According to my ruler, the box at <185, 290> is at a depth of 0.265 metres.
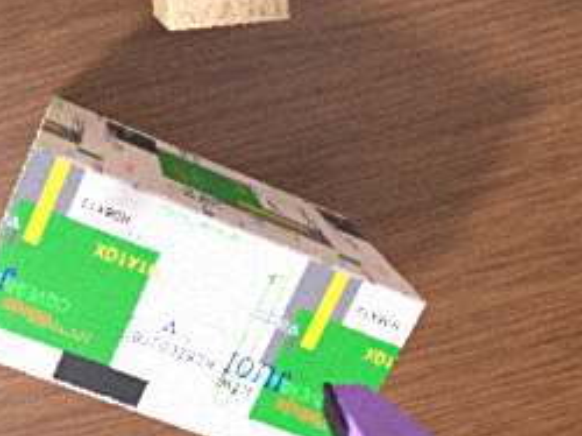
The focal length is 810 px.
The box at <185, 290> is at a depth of 0.265 metres.
